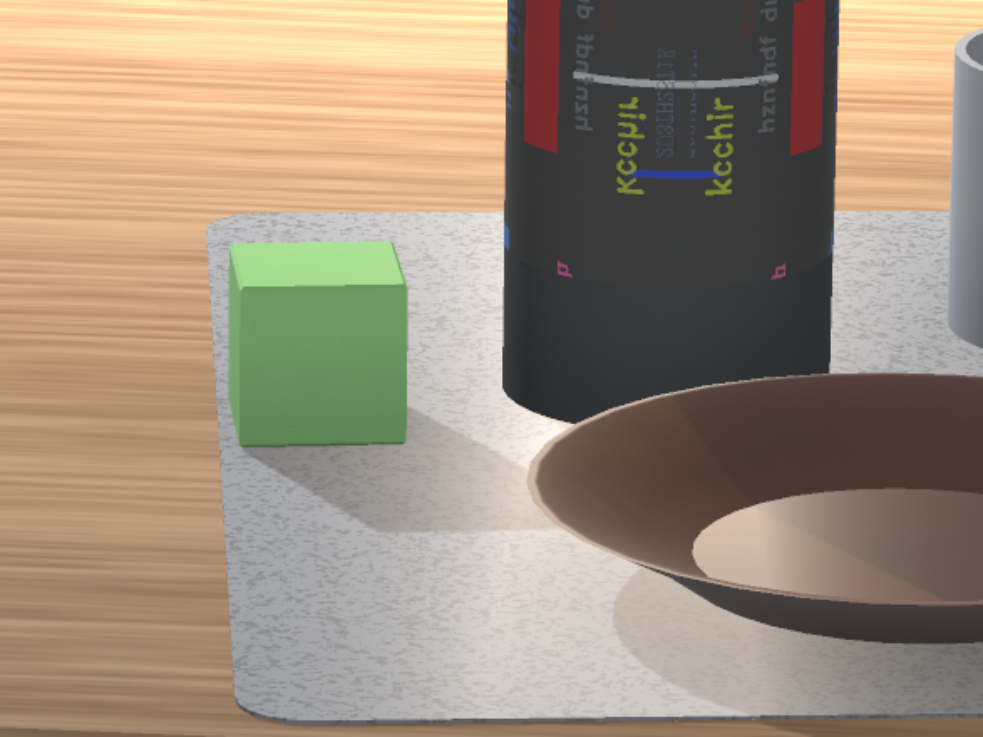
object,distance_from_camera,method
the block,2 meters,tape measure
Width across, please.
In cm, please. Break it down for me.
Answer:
Depth = 200.0 cm (your figure)
Edges: (230, 344), (406, 344)
Size in pixels = 406 - 230 = 176 px
Focal length ~ 7430 px
True size = depth * size in pixels / focal length = 200.0 * 176 / 7430 = 4.7 cm
